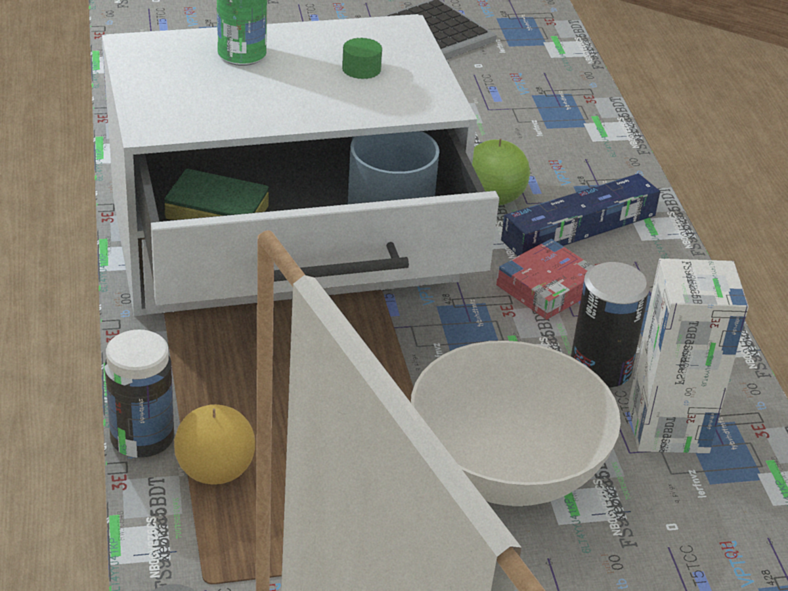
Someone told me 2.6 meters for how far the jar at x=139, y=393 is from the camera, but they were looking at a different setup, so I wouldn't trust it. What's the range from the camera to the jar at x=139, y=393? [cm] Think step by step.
Actual span: about 12.5 cm
Edge pixels: (135, 329), (143, 457)
Span in the image = sqrt((143 - 135)^2 + (457 - 329)^2) = 128 px
Focal length: about 1510 px
Depth = focal length * actual span / span in the image = 1510 * 12.5 / 128 = 147.5 cm
